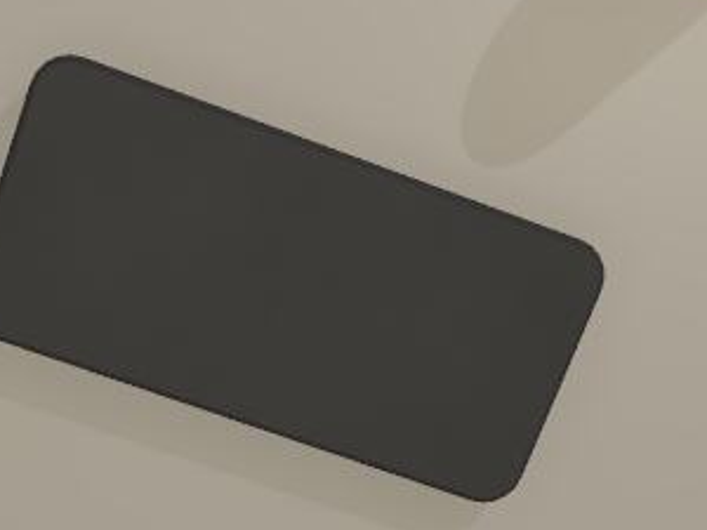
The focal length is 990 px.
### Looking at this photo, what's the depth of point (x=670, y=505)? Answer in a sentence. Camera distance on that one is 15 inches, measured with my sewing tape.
I'll go with the given 15 inches.

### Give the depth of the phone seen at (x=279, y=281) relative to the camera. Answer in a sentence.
The camera is 13.3 inches from the phone seen at (x=279, y=281).

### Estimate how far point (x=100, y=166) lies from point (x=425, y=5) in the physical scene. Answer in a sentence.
It comes to 4.8 inches.

